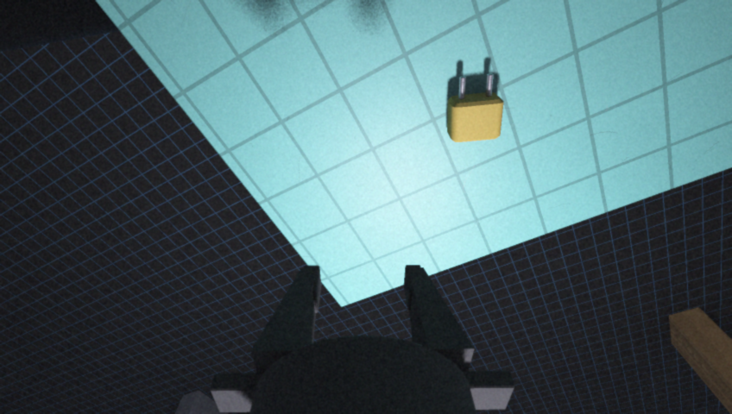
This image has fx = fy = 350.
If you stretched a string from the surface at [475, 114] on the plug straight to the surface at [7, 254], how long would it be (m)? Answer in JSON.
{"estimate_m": 1.772}
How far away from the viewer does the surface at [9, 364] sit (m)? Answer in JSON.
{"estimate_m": 1.669}
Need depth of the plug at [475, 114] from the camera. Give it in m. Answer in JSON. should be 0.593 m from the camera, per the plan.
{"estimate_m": 0.247}
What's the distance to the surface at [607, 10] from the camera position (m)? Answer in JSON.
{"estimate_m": 0.233}
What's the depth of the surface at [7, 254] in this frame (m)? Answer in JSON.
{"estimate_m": 1.297}
